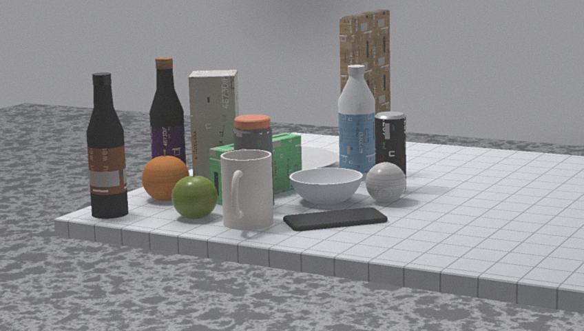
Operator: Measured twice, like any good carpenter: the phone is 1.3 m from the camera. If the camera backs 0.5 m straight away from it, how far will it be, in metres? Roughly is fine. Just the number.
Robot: 1.8
